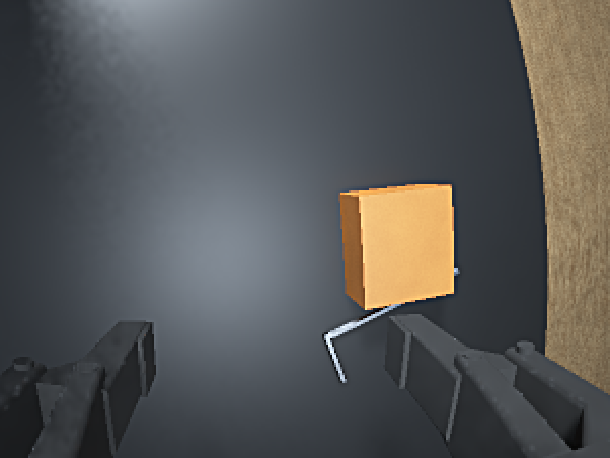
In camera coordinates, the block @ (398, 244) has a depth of 18 centimeters.
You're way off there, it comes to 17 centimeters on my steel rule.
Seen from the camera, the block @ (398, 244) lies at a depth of 17 centimeters.
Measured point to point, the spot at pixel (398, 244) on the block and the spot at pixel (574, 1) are 133 centimeters apart.
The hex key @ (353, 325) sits 19 centimeters from the camera.
